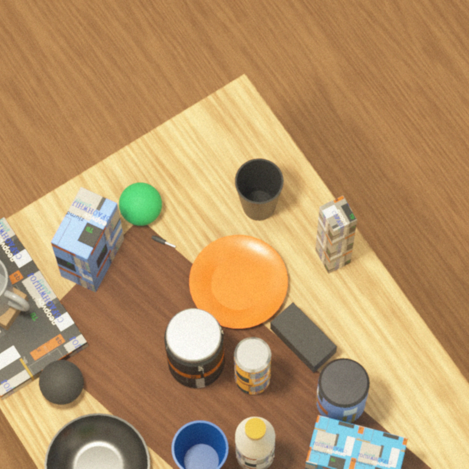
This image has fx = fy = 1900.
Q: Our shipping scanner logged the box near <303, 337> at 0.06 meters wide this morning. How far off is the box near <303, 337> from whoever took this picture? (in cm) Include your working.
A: Physical size = 6.0 cm (from the question)
Endpoints: (291, 349), (315, 325)
Size in the image = sqrt((315 - 291)^2 + (349 - 325)^2) = 34 px
Depth = focal length * physical size / size in the image = 1900 * 6.0 / 34 = 335.3 cm
